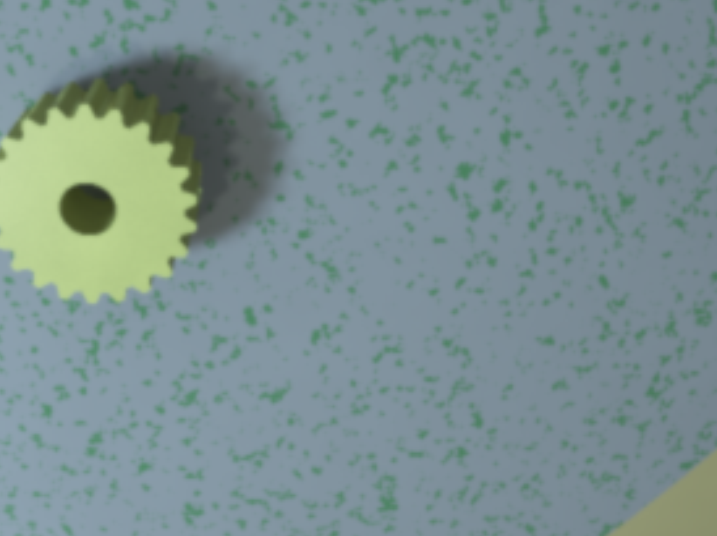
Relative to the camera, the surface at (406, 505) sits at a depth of 0.284 metres.
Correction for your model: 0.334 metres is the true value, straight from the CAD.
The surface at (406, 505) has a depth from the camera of 0.334 metres.
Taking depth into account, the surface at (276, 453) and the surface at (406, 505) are 0.06 metres apart.
